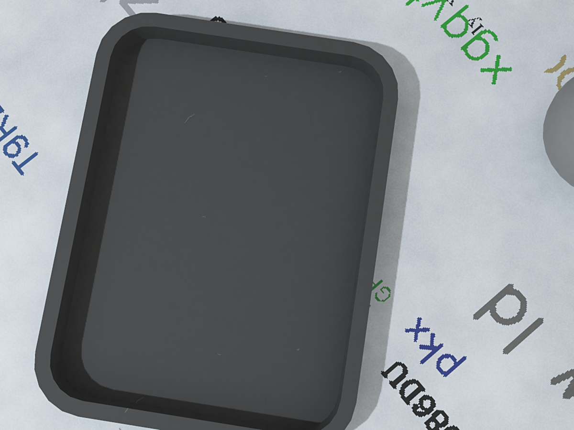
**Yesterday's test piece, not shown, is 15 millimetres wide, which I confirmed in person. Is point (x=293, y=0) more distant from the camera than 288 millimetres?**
yes

